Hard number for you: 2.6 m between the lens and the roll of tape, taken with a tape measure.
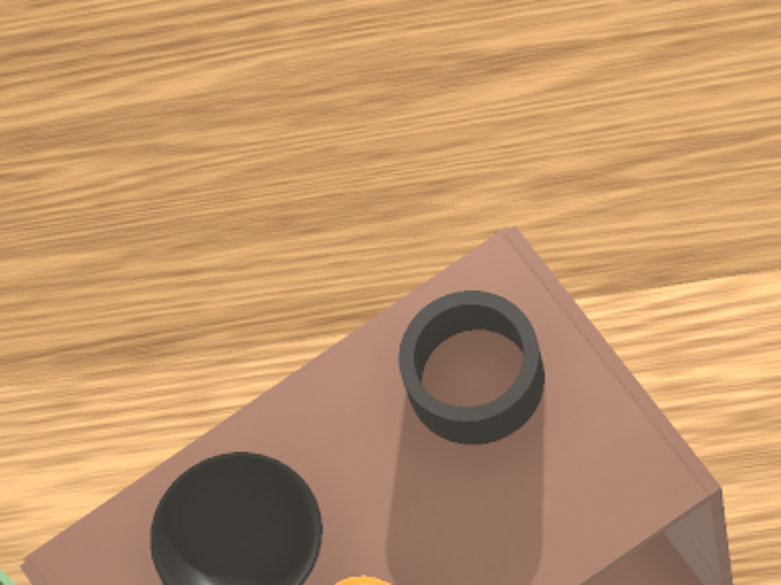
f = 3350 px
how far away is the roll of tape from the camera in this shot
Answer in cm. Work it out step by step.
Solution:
Depth ≈ 260.0 cm (your figure)
So the depth is 260.0 cm.
